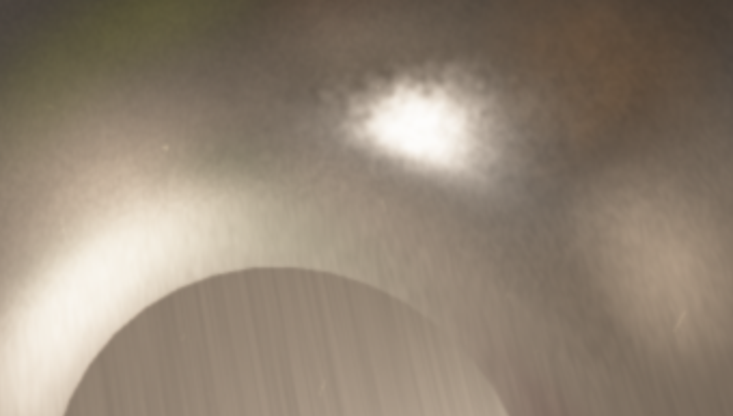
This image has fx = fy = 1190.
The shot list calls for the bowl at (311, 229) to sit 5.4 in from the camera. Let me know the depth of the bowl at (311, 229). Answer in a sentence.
Measured from the camera, the bowl at (311, 229) is 8.5 in away.
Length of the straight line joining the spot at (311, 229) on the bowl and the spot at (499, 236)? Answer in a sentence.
The Euclidean distance from the spot at (311, 229) on the bowl to the spot at (499, 236) measures 1.3 in.
